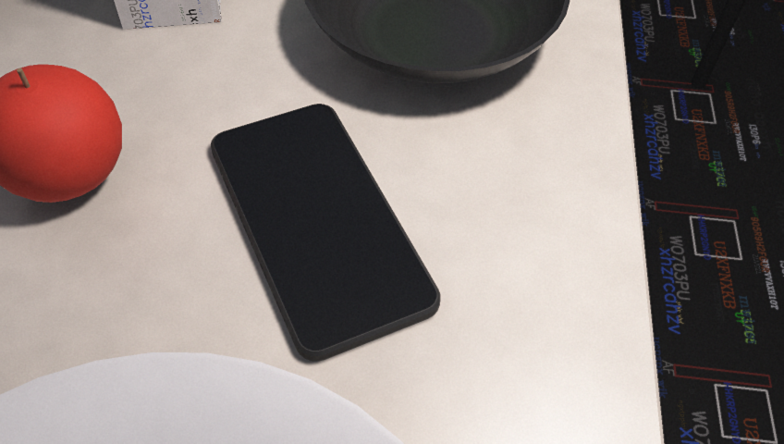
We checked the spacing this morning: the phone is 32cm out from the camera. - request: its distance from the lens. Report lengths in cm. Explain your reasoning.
Distance = 32.0 cm (as stated)
No estimate is needed, so the answer is 32.0 cm.
